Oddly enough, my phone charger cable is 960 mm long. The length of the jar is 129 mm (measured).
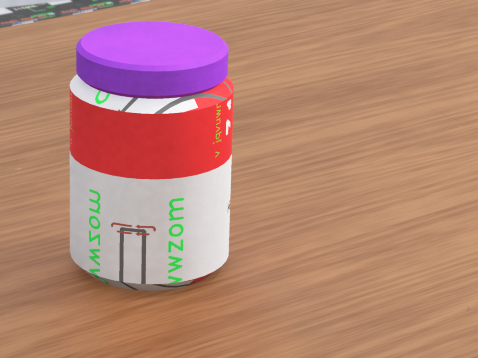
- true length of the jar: 129 mm
